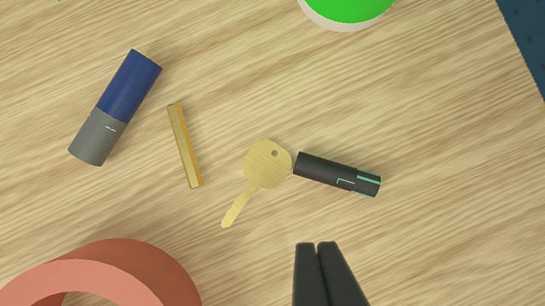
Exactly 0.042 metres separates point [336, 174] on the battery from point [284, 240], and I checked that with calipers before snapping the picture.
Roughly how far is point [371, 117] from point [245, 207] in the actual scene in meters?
about 0.076 metres
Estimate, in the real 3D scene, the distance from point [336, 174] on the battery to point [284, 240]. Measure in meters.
0.042 metres
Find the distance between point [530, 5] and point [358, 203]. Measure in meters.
about 0.415 metres
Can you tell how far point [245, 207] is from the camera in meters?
about 0.179 metres
